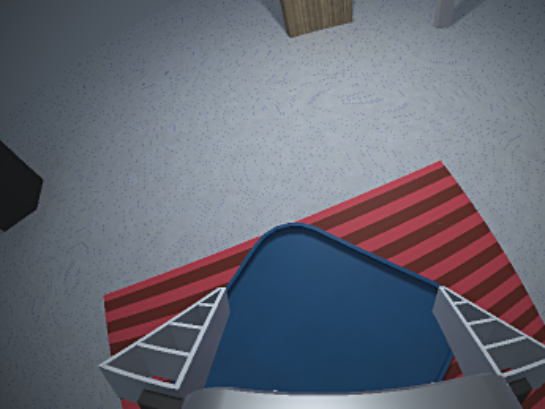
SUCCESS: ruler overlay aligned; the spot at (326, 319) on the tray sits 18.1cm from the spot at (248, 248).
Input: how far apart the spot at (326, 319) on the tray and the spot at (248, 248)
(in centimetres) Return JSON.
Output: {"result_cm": 18.1}
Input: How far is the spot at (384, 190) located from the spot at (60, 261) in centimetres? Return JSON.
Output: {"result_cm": 258.1}
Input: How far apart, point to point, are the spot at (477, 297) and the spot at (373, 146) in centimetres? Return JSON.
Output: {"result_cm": 157.4}
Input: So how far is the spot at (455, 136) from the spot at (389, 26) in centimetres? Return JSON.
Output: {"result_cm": 173.1}
